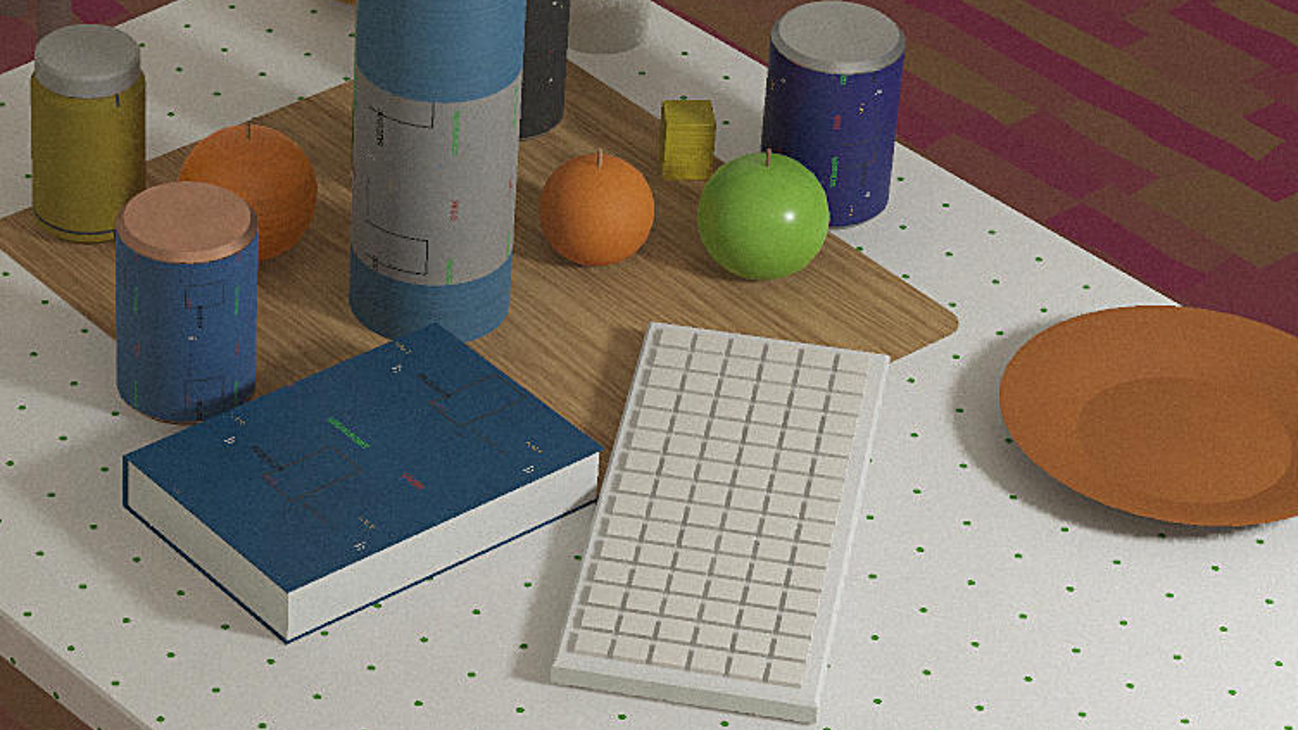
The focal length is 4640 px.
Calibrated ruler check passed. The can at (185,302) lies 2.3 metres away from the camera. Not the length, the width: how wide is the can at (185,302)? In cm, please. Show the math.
Distance = 230.0 cm (your figure)
Edges: (116, 302), (256, 302)
Apparent size = 256 - 116 = 140 px
Actual size = distance × apparent size / focal length = 230.0 × 140 / 4640 = 6.9 cm
